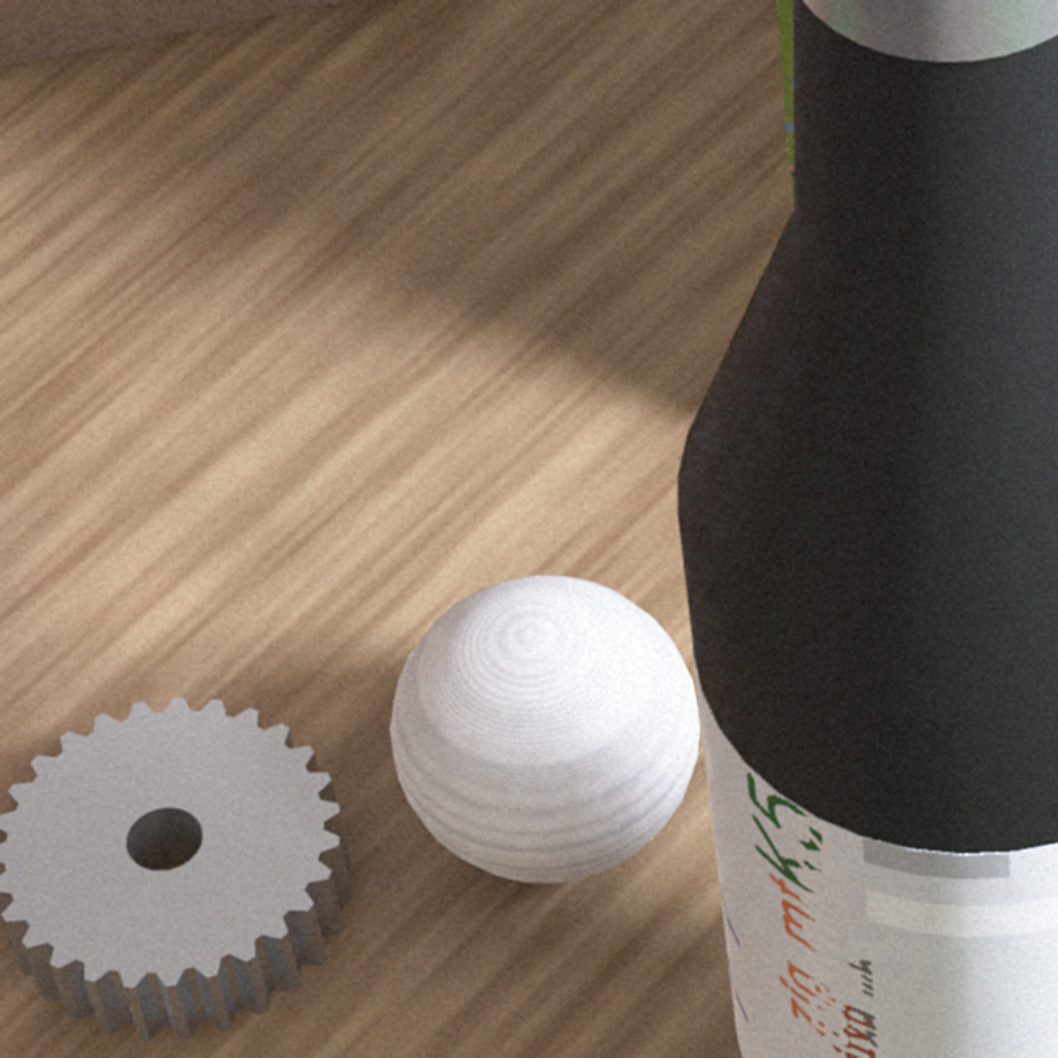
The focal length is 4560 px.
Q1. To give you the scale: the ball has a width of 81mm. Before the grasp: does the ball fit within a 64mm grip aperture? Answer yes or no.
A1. No.

